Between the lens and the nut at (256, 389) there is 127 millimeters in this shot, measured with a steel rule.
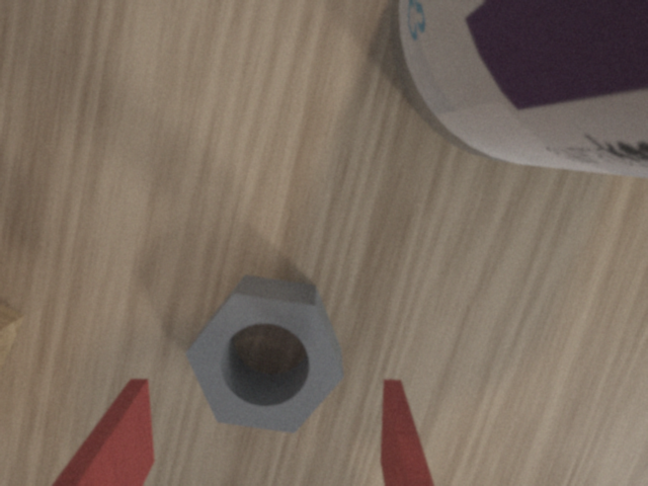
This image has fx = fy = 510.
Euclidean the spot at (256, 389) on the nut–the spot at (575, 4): 109 millimeters
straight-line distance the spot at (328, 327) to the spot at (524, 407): 60 millimeters
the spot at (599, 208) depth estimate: 128 millimeters
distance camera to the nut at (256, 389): 127 millimeters
